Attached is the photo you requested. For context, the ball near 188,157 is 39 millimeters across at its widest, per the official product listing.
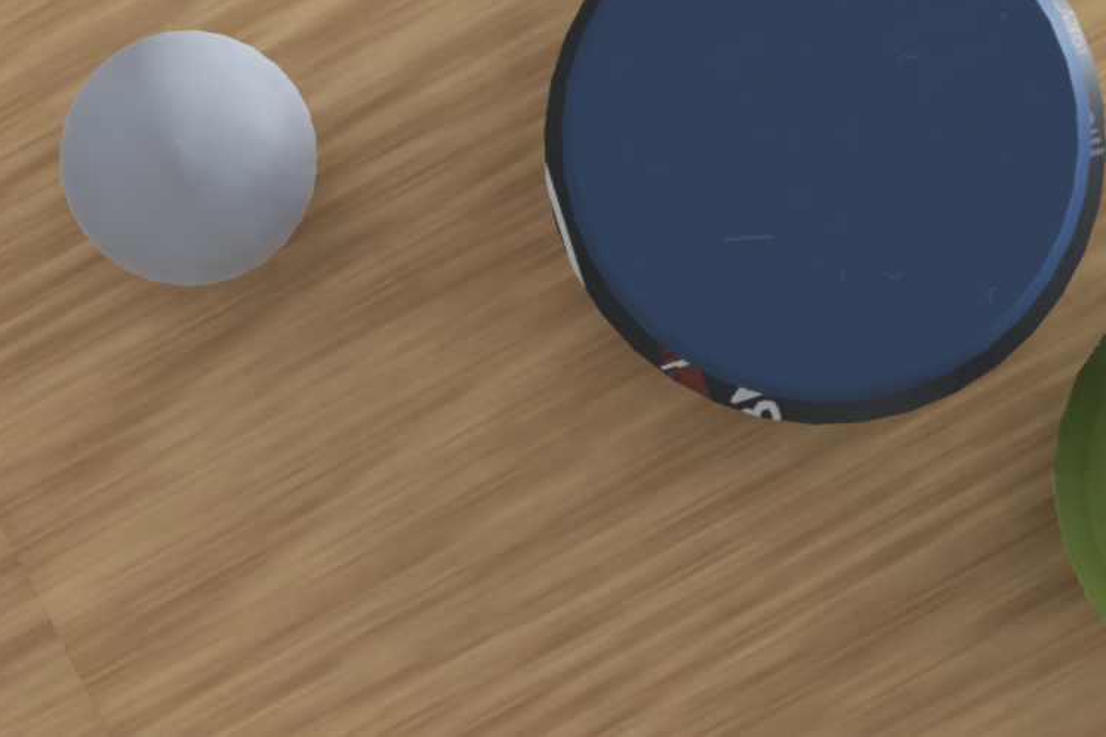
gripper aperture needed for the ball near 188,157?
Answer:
That's given as 39 millimeters.
